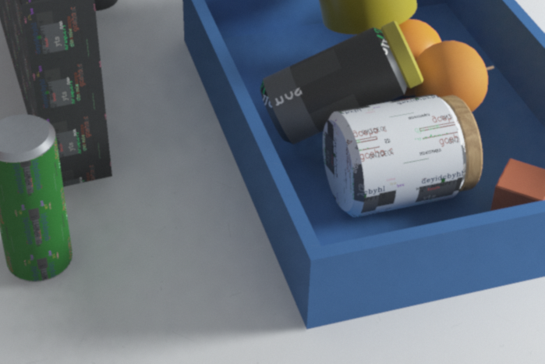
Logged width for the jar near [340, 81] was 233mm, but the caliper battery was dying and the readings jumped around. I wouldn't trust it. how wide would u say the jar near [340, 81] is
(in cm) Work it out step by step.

Distance ≈ 91.3 cm
Endpoints: (325, 50), (351, 108)
Span in pixels = √((351 - 325)² + (108 - 50)²) = 64 px
Focal length ≈ 1070 px
Physical span = distance · span in pixels / focal length = 91.3 · 64 / 1070 = 5.5 cm
